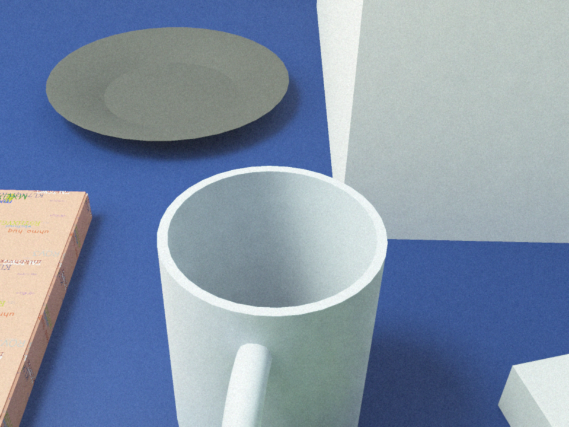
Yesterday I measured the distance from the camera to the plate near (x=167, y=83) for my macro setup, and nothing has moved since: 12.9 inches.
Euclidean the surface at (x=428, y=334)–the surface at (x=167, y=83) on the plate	7.2 inches
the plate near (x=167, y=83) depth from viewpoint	12.9 inches
